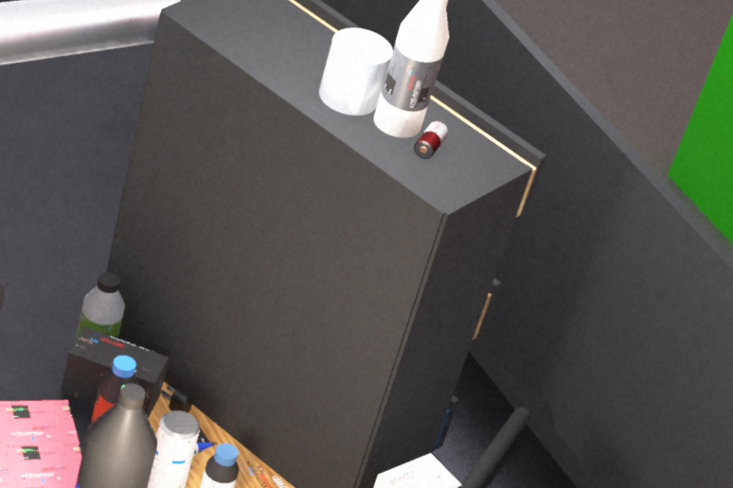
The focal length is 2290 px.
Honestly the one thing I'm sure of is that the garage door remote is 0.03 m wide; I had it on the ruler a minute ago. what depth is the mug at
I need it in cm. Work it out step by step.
Real size ≈ 7.4 cm
Edge pixels: (326, 64), (383, 79)
Size in the image = √((383 - 326)² + (79 - 64)²) = 59 px
Distance from the camera = focal length · real size / size in the image = 2290 · 7.4 / 59 = 287.2 cm
